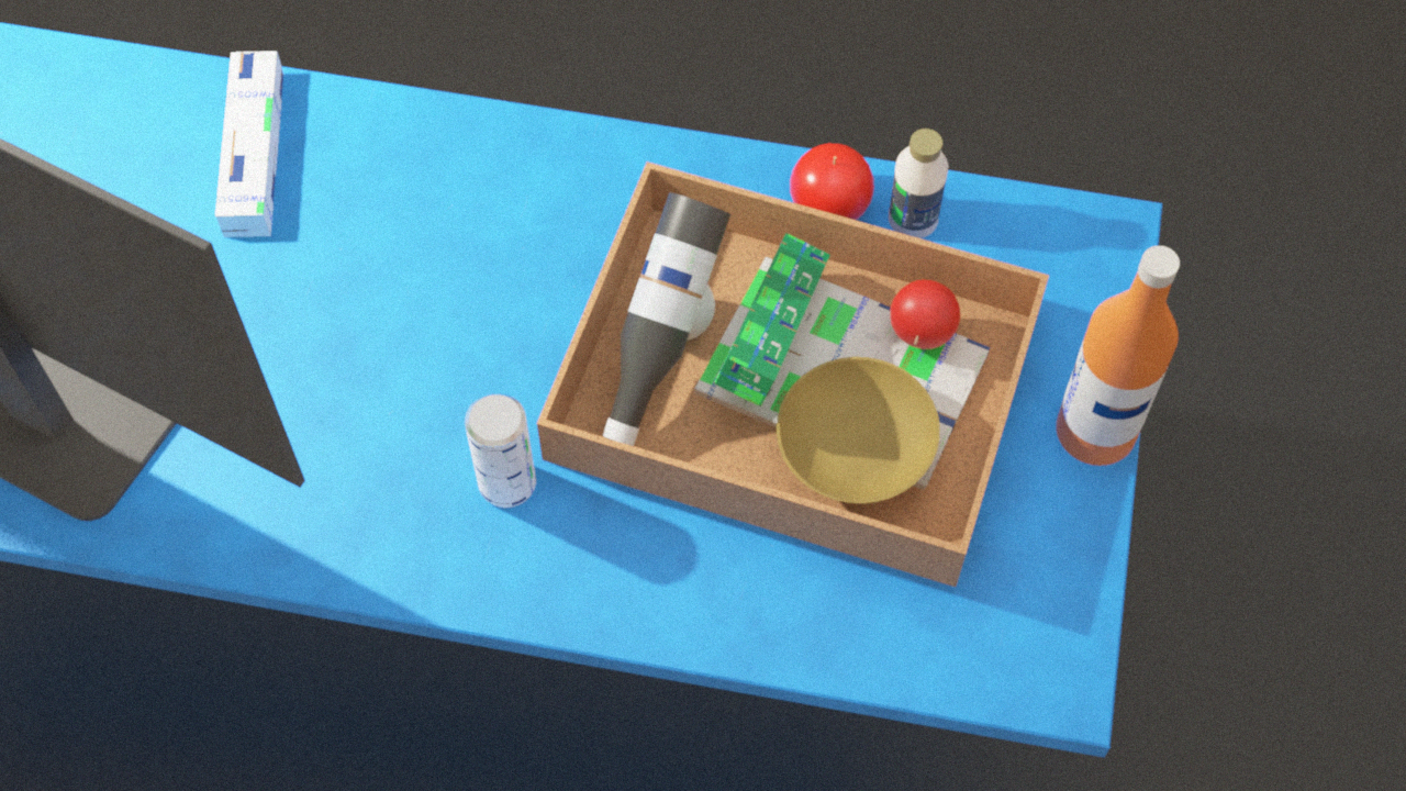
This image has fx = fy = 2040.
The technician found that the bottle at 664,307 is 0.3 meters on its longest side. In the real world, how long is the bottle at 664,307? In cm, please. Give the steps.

Physical span = 30.0 cm (as stated)
There's nothing to calculate: the length is 30.0 cm.
